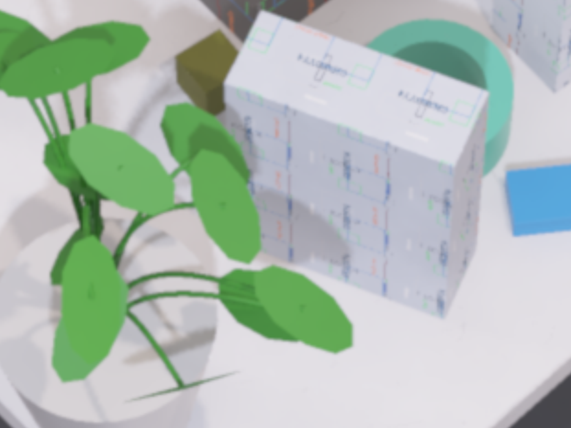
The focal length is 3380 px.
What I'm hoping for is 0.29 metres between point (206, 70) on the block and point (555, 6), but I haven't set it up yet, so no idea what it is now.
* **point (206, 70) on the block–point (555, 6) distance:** 0.25 metres
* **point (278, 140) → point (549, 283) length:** 0.25 metres
